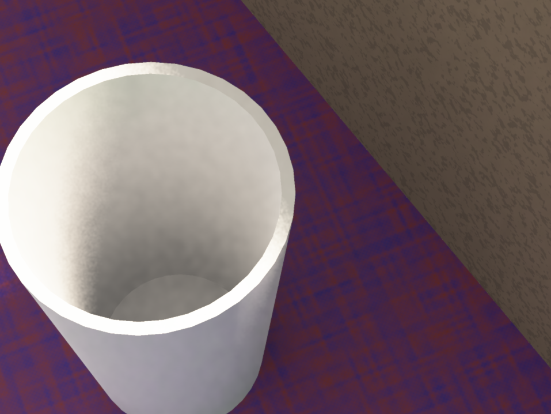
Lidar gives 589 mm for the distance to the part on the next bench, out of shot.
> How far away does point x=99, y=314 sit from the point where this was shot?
442 mm.
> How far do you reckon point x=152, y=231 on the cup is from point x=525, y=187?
Looks like 103 mm.
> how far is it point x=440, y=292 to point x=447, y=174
It comes to 42 mm.
